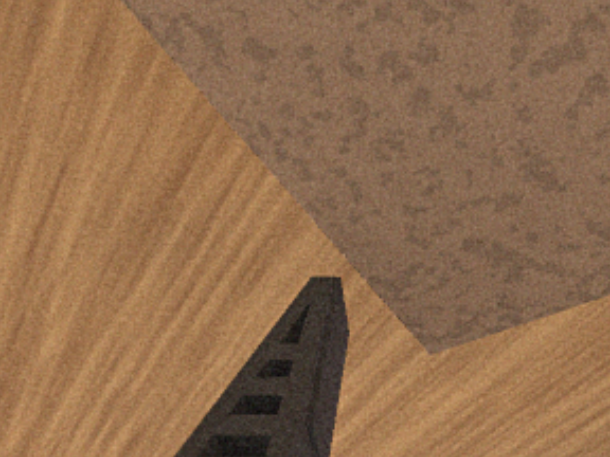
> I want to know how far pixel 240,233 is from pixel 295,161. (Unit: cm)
~11.8 cm
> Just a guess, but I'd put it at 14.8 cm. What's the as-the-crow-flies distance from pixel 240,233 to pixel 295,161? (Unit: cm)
~11.8 cm
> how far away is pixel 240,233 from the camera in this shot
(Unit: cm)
~22.4 cm
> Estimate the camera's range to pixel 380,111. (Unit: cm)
~9.9 cm
